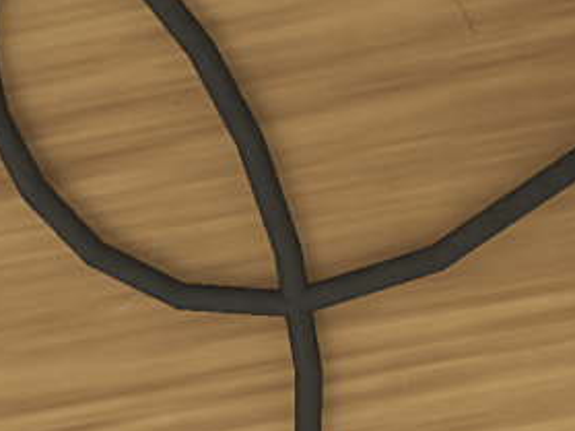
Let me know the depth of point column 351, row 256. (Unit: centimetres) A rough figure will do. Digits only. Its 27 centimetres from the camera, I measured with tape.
27
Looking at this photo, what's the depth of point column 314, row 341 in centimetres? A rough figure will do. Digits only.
27
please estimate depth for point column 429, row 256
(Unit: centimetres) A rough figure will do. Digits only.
26
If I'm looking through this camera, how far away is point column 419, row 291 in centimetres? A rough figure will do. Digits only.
27
